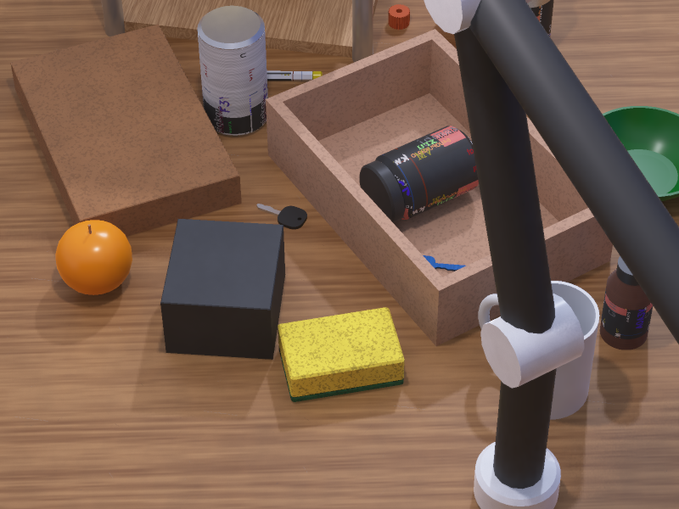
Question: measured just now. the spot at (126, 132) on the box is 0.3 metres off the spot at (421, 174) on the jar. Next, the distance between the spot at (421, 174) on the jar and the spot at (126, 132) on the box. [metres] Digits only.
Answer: 0.3

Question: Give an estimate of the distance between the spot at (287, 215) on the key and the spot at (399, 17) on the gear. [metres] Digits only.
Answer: 0.31

